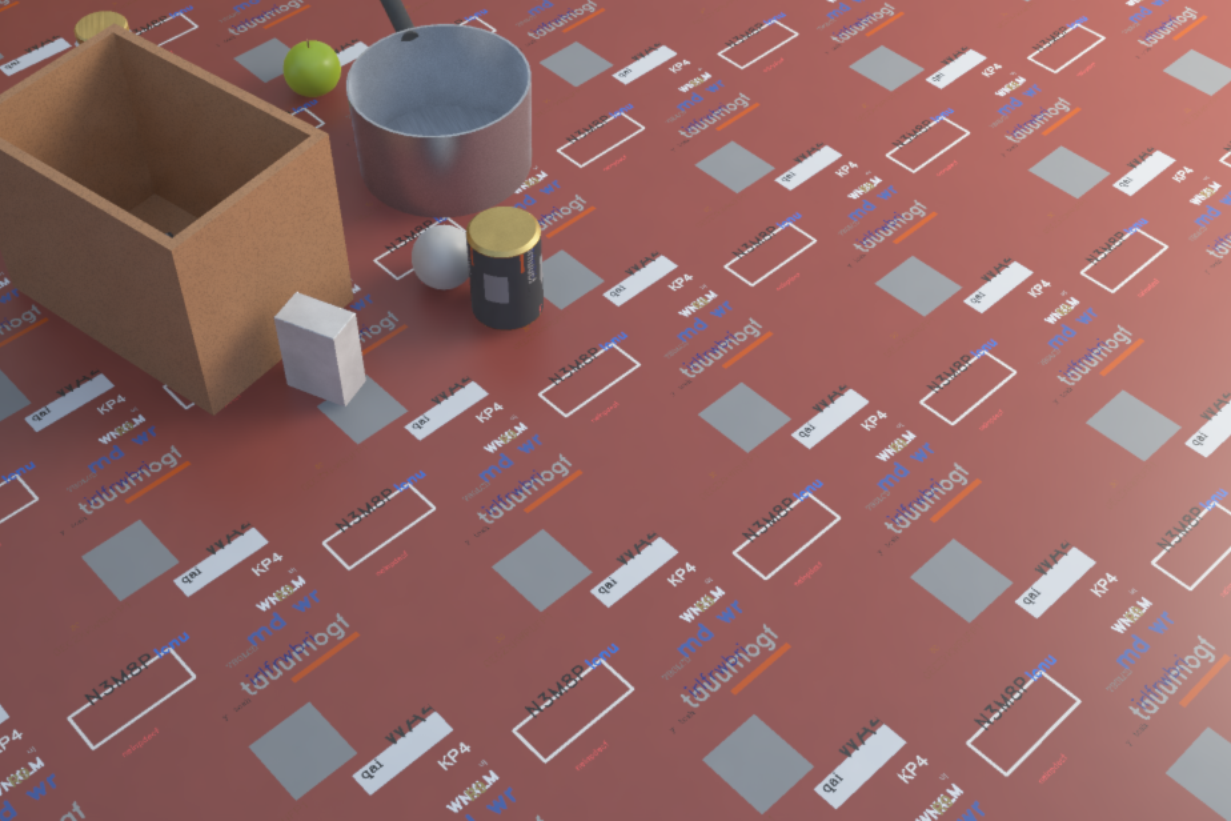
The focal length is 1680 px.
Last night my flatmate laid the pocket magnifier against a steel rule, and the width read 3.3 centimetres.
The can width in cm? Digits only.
7

